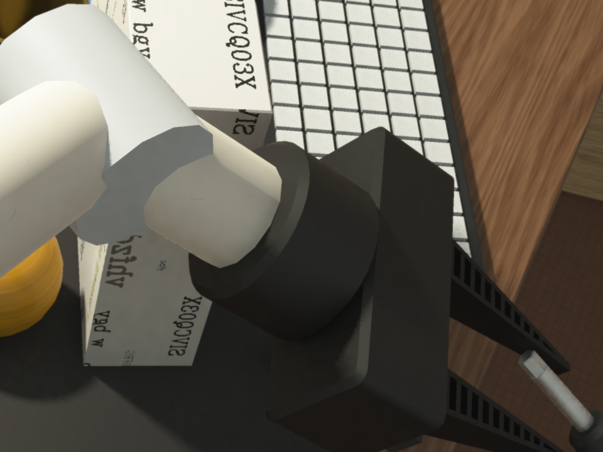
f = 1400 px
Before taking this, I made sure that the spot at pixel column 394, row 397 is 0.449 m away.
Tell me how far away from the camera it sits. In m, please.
0.449 meters

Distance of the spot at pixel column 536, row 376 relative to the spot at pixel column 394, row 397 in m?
Approx. 0.12 meters

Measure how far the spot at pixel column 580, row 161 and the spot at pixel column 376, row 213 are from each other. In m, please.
Approx. 1.25 meters

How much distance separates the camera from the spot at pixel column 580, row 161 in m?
Approx. 1.677 meters

